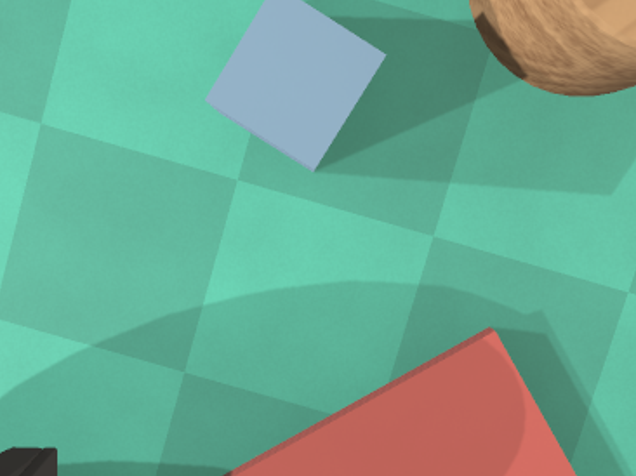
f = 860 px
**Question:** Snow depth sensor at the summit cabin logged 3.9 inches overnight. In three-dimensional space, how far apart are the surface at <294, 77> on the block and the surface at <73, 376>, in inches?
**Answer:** 3.7 inches

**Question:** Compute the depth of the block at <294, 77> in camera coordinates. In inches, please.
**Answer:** 6.9 inches

